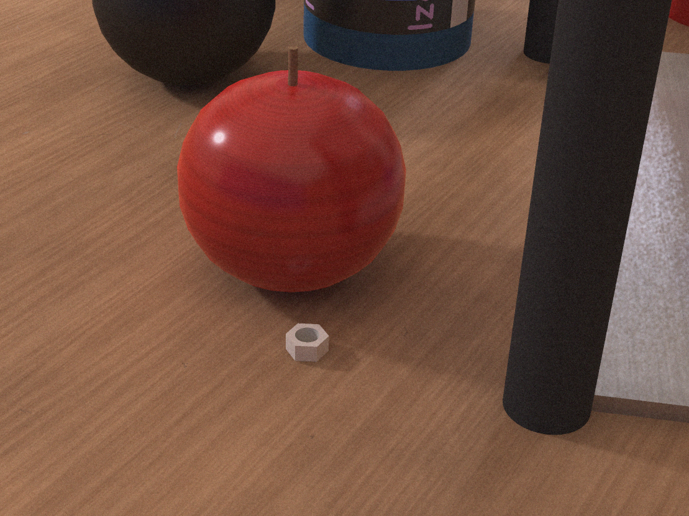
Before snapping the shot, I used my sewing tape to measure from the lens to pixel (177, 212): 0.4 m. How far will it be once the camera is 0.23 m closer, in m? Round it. 0.17
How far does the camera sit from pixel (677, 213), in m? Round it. 0.4
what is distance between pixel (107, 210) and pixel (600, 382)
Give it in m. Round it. 0.18
